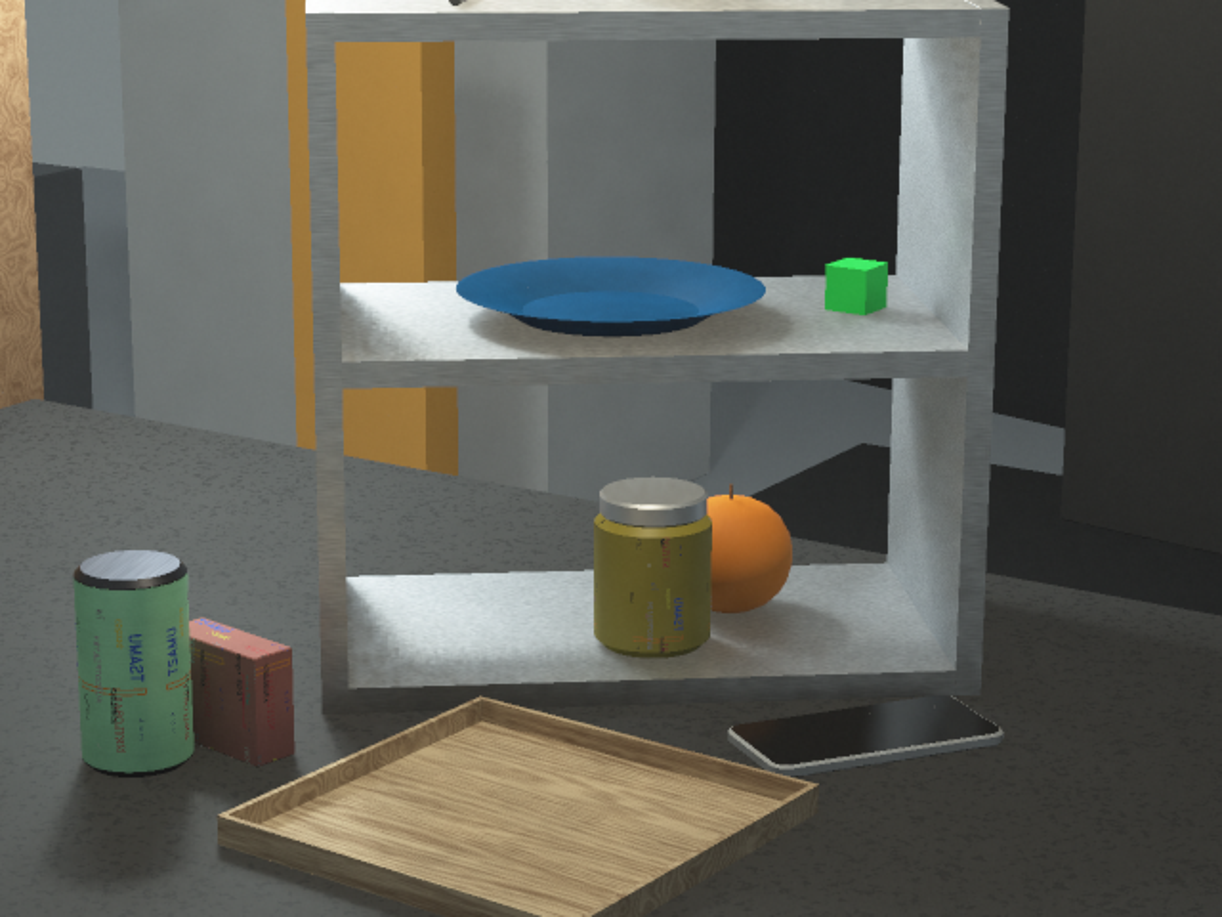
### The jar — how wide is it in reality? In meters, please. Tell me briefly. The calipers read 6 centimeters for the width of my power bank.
About 0.07 m across.

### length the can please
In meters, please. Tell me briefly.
Roughly 0.13 m at its longest.

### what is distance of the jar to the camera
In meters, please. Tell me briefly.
Looks like 1.82 m.

